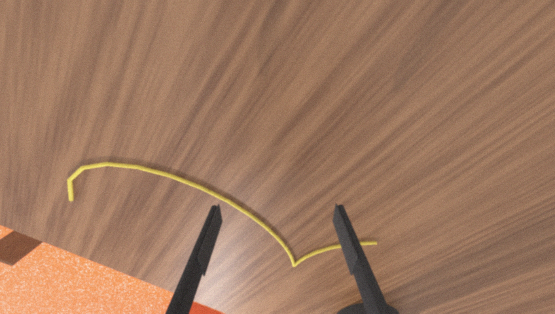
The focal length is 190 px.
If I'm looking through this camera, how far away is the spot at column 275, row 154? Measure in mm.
153

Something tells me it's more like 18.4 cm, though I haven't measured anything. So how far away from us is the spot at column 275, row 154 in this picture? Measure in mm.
153

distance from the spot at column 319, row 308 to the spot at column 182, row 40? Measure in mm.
341

